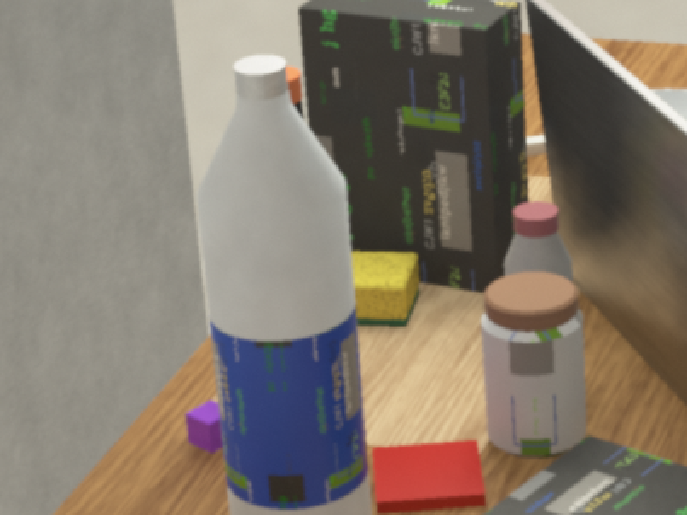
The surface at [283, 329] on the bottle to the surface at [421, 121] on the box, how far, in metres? 0.39 m.
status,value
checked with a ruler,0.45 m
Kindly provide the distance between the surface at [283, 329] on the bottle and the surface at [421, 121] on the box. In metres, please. 0.45 m.
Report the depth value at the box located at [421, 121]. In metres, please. 2.12 m.
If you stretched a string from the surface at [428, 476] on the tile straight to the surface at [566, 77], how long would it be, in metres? 0.36 m.
